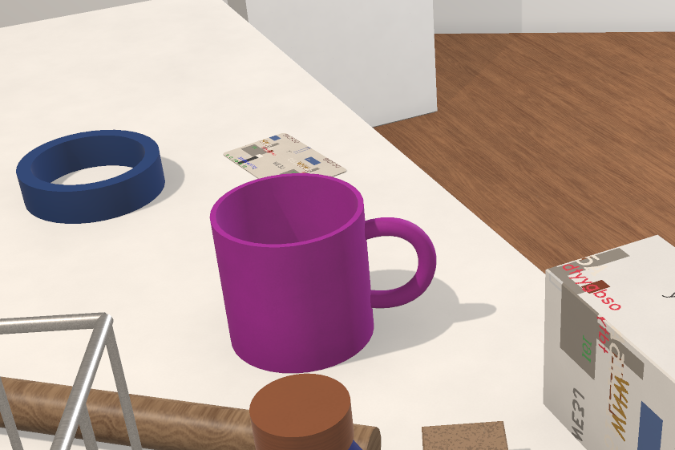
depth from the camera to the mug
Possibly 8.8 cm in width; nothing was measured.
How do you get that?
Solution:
Actual span ~ 11.3 cm
Edges: (221, 285), (434, 249)
Span in the image = sqrt((434 - 221)**2 + (285 - 249)**2) = 216 px
Focal length ~ 1100 px
Distance from the camera = focal length * actual span / span in the image = 1100 * 11.3 / 216 = 57.5 cm
